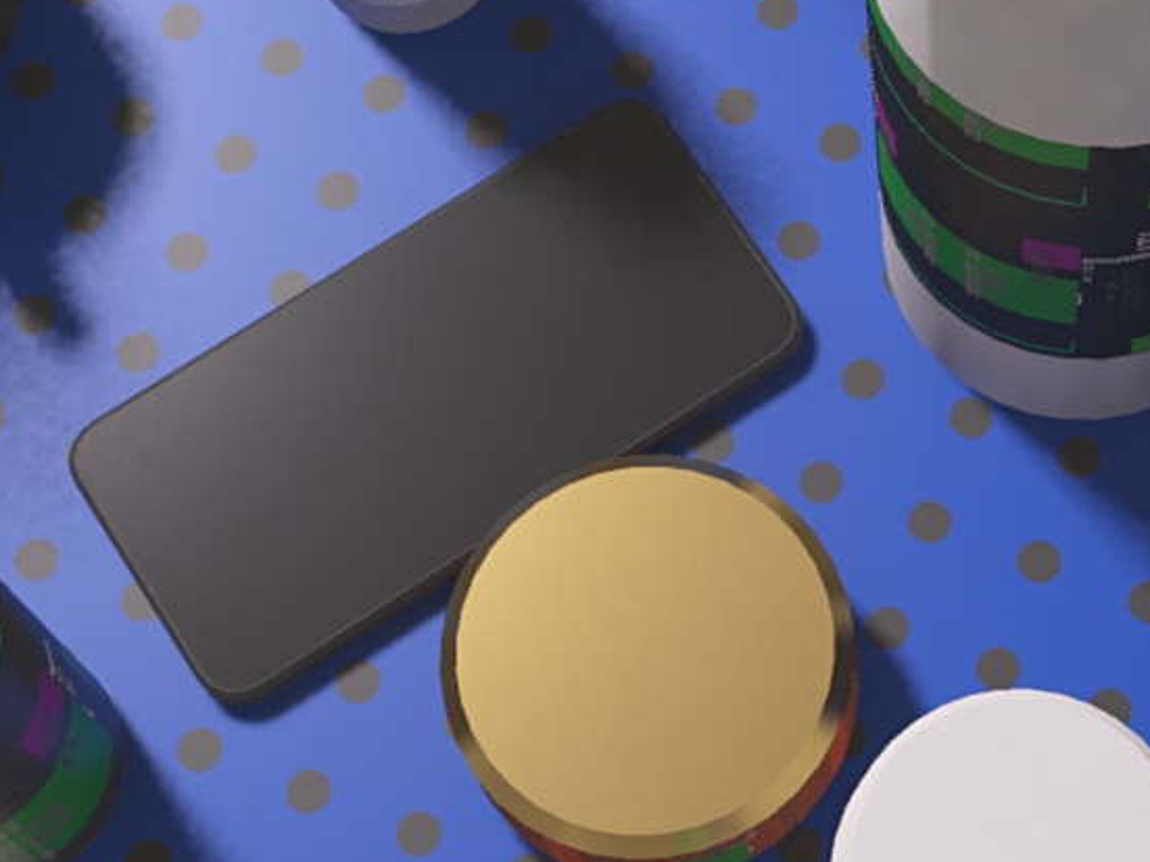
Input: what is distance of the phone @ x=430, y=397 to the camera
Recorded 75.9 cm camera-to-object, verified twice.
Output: 75.9 cm
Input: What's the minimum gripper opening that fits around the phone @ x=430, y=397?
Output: 6.7 cm
